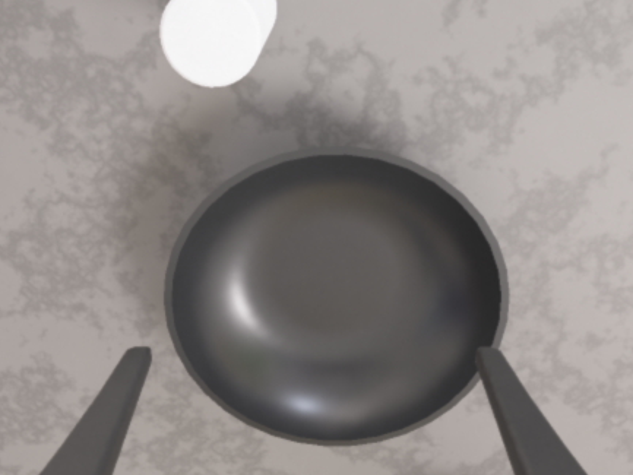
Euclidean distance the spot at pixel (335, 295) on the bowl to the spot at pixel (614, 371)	12.9 cm
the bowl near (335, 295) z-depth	29.8 cm
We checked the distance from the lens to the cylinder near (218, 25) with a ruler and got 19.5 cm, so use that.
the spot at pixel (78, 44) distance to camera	26.1 cm
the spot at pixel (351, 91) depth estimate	26.7 cm
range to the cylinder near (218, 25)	19.5 cm
